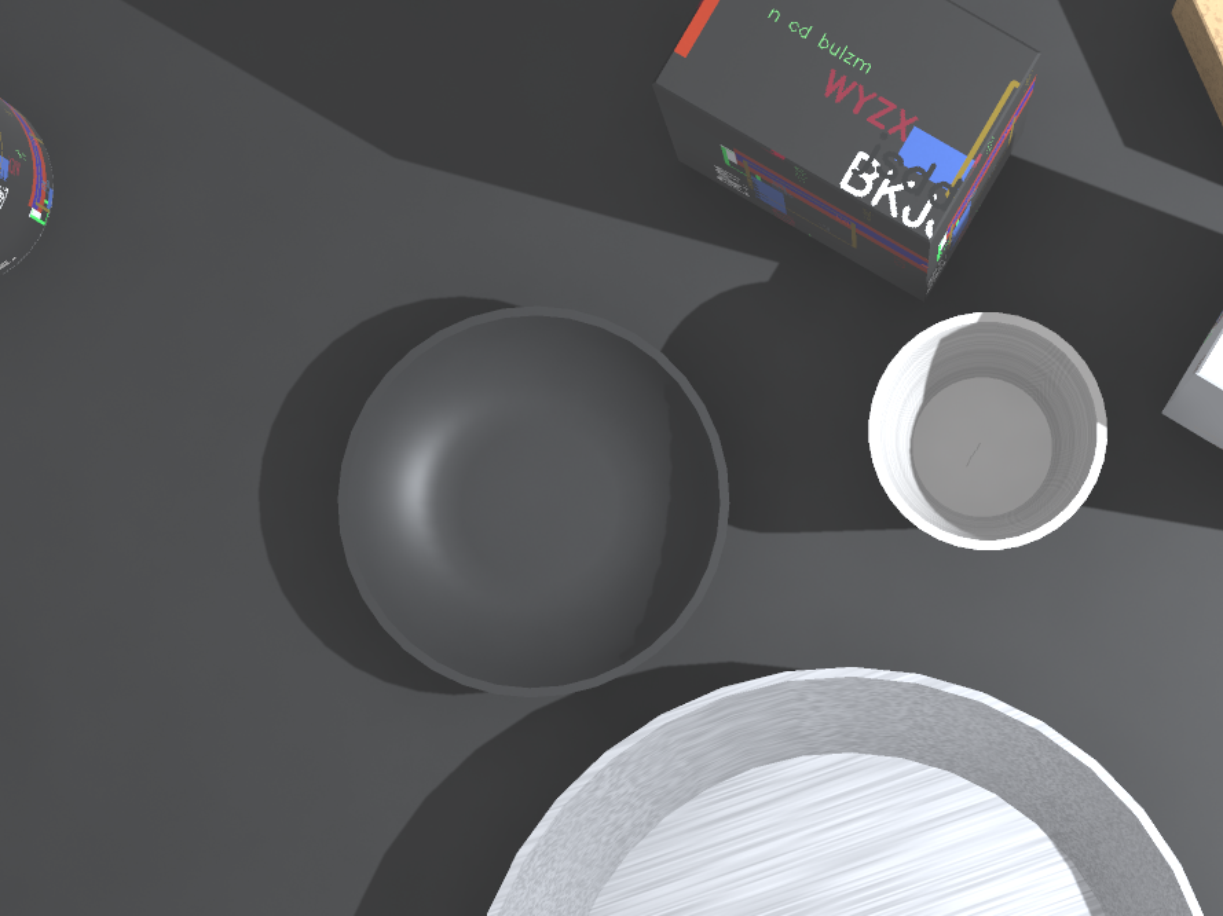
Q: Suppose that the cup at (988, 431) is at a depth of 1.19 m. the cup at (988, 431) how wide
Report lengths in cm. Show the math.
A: Depth = 119.0 cm (as stated)
Opposite edges: (870, 431), (1106, 431)
Size in pixels = 1106 - 870 = 236 px
Focal length ≈ 4300 px
Real size = depth × size in pixels / focal length = 119.0 × 236 / 4300 = 6.5 cm
